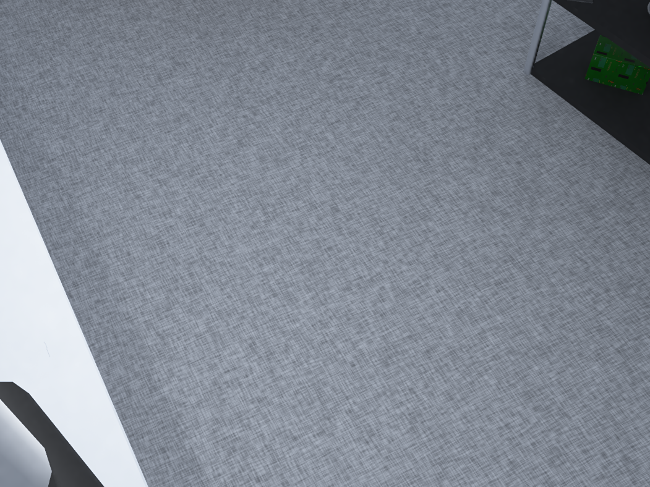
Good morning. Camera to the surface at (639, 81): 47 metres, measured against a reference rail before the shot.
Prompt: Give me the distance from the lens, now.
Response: About 1.89 metres, going by the photo. Is 47 metres a typo?

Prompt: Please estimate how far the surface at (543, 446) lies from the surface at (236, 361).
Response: ~0.53 metres

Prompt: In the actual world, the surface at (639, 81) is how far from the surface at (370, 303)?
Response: ~0.8 metres

